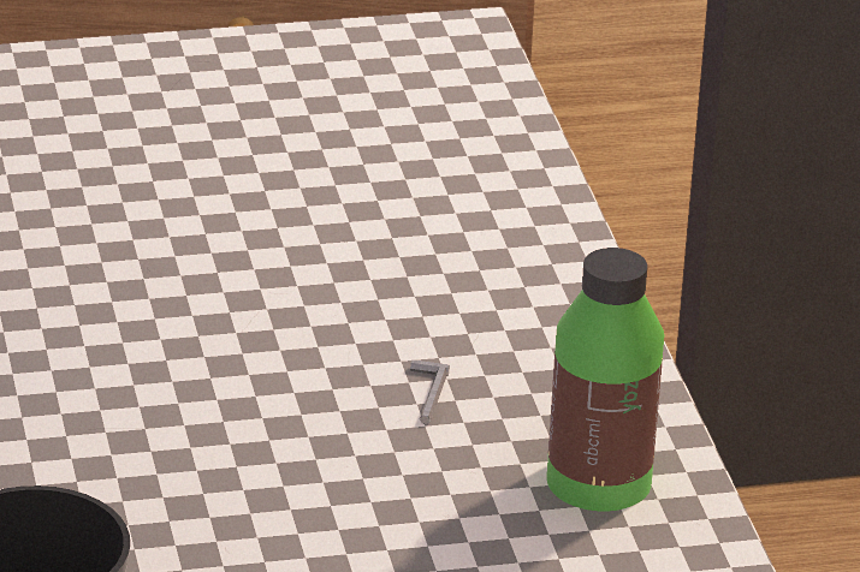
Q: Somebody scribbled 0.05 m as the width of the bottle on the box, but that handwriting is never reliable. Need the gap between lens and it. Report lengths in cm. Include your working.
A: Physical size ≈ 5.0 cm
Edges: (554, 375), (659, 383)
Size in pixels = √((659 - 554)² + (383 - 375)²) = 105 px
Focal length ≈ 3650 px
Distance from the camera = focal length · physical size / size in pixels = 3650 · 5.0 / 105 = 173.8 cm
